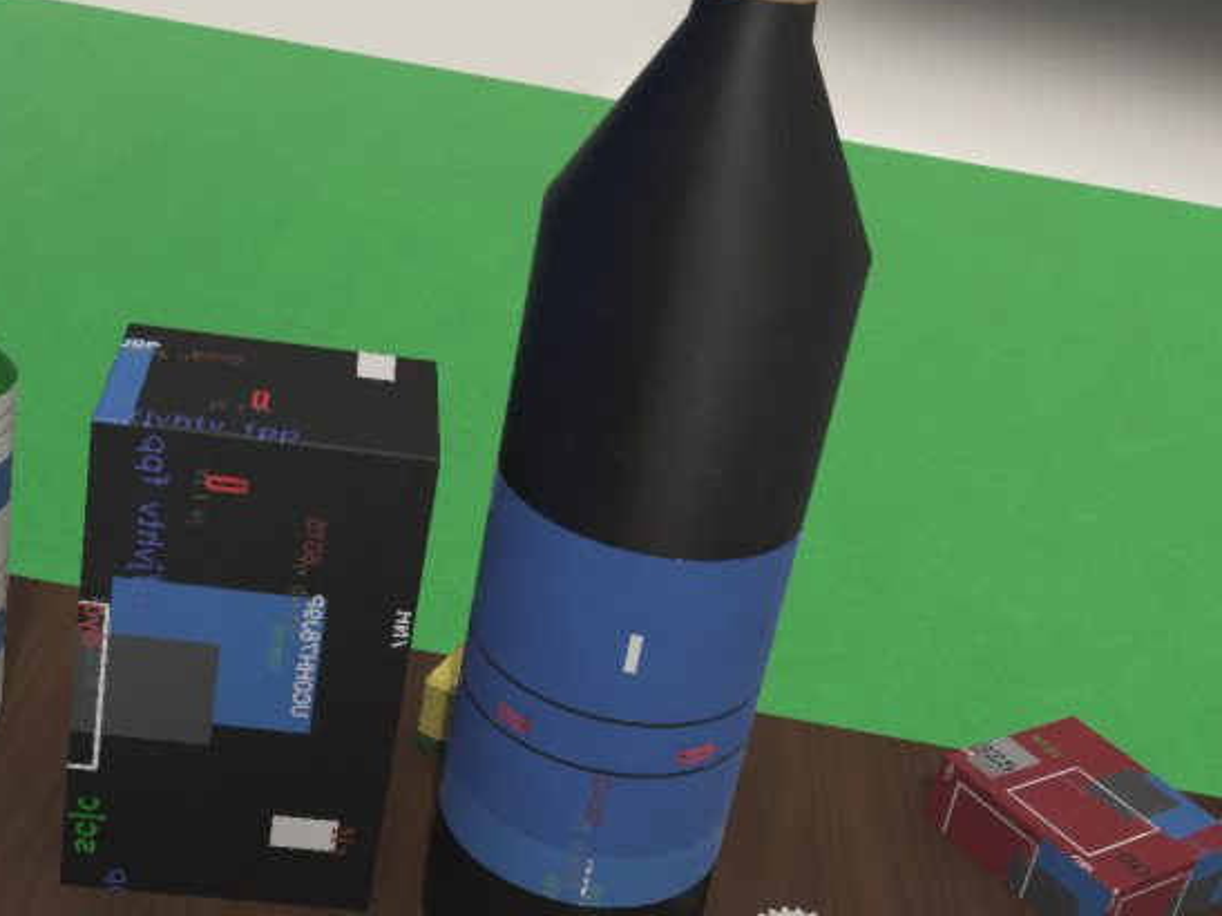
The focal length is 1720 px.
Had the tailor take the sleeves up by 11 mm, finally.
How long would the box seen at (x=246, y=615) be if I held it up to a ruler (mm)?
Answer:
around 170 mm
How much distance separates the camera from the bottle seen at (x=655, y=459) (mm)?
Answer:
around 435 mm
